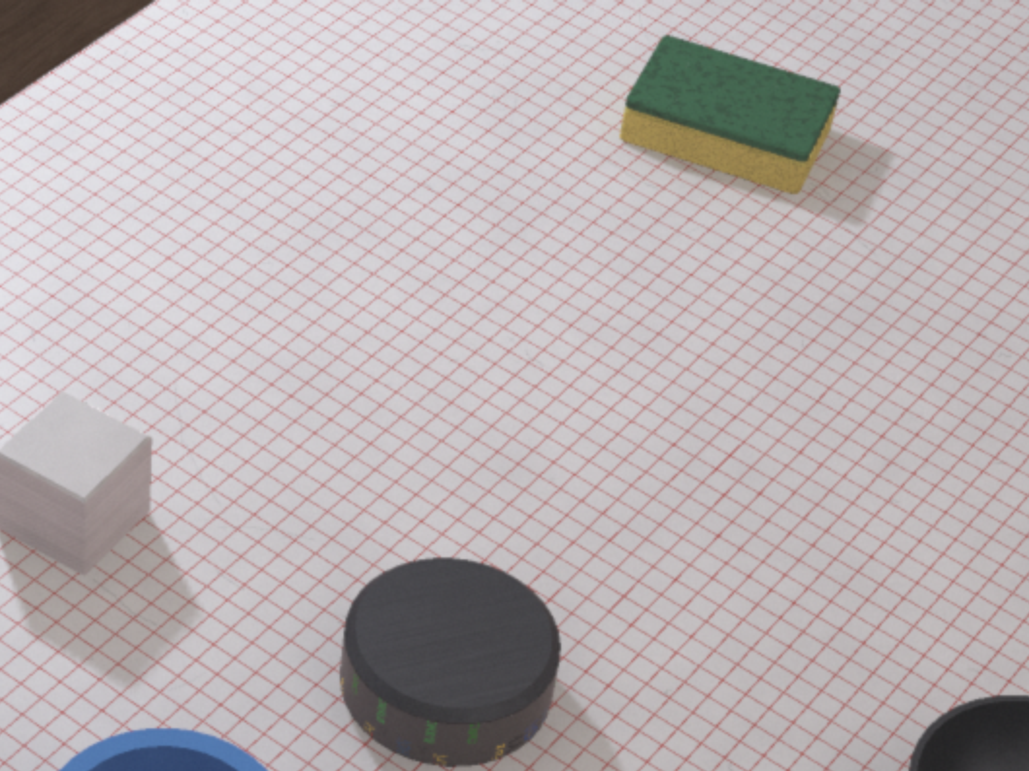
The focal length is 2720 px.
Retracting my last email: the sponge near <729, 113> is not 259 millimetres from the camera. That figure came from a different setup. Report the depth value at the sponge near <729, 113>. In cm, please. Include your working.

Physical size ≈ 9.5 cm
Edge pixels: (634, 84), (824, 142)
Apparent size = √((824 - 634)² + (142 - 84)²) = 199 px
Depth = focal length × physical size / apparent size = 2720 × 9.5 / 199 = 129.8 cm
